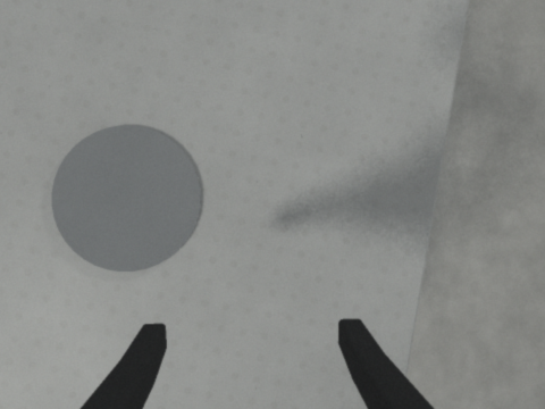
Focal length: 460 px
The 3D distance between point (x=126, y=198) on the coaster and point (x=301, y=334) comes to 135 millimetres.
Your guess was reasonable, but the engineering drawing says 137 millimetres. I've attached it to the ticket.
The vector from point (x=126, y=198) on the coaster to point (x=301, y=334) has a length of 137 millimetres.
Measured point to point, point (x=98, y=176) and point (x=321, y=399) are 195 millimetres apart.
